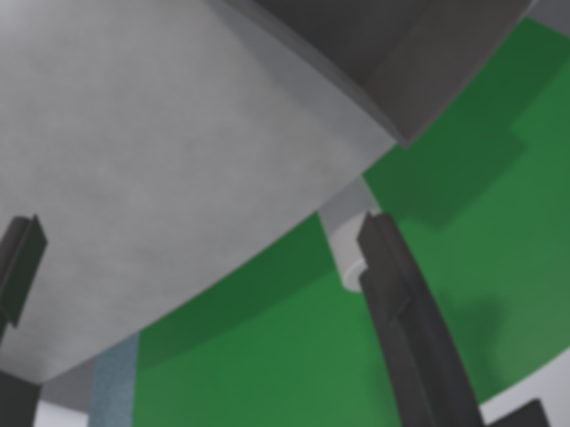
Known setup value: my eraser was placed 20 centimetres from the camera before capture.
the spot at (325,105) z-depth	29 centimetres
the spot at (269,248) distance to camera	90 centimetres
